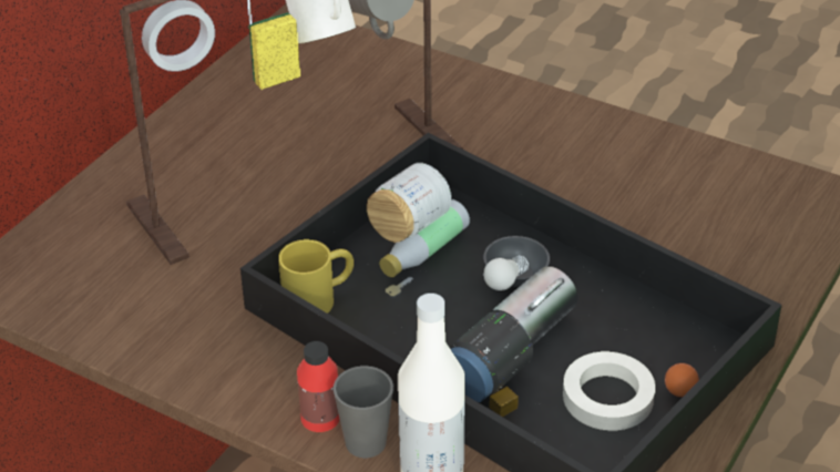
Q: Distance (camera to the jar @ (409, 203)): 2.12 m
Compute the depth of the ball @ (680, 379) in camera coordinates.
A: 1.96 m
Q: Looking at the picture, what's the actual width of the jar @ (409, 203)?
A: 0.08 m
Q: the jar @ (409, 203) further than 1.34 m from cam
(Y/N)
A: Y
